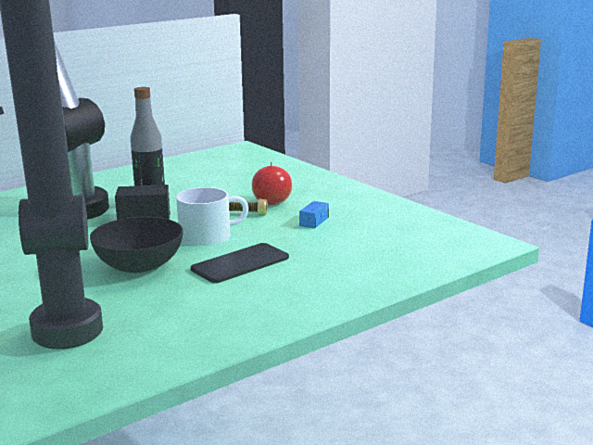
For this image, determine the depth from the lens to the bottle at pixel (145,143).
159.5 cm.
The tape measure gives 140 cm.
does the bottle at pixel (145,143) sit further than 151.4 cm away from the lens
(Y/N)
N.
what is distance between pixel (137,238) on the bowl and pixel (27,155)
36.1 cm.
